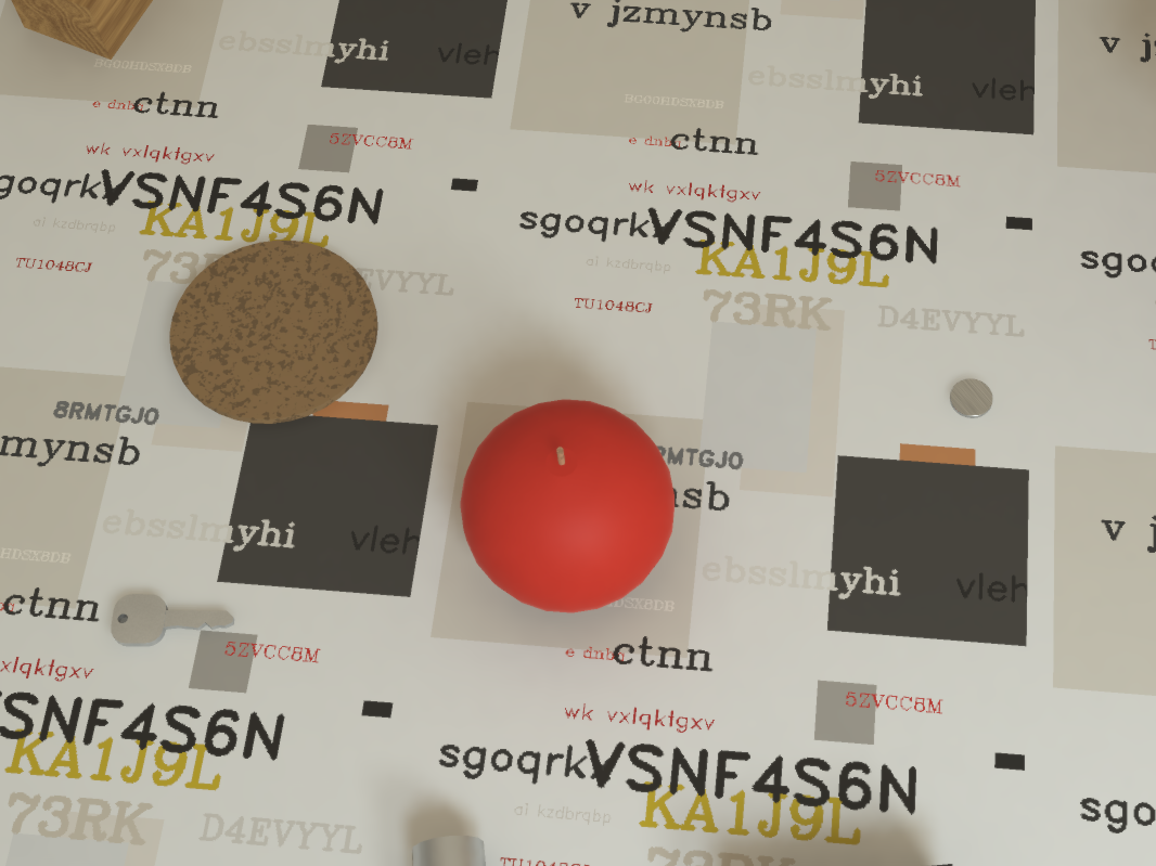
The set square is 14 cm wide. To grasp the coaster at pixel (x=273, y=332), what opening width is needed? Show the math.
Depth ≈ 86.5 cm
Edge pixels: (174, 360), (373, 303)
Size in the image = √((373 − 174)² + (360 − 303)²) = 207 px
Focal length ≈ 2020 px
Physical size = depth × size in the image / focal length = 86.5 × 207 / 2020 = 8.9 cm
